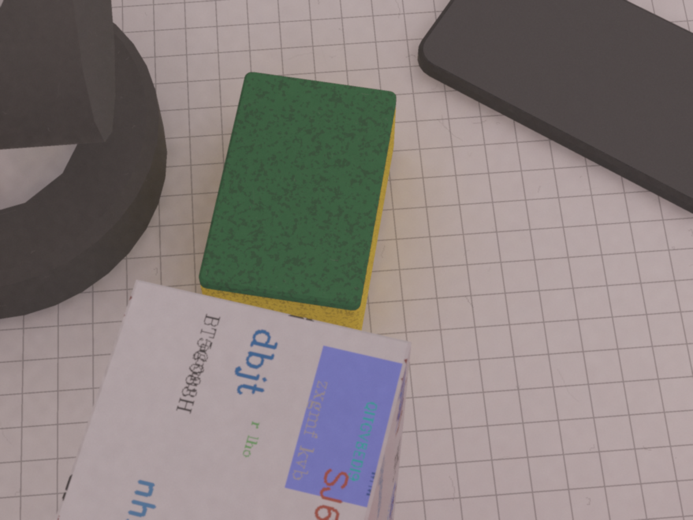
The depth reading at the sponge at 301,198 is 523 mm.
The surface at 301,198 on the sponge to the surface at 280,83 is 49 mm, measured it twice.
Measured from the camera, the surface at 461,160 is 576 mm away.
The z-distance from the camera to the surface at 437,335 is 544 mm.
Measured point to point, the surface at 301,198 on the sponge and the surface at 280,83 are 49 mm apart.
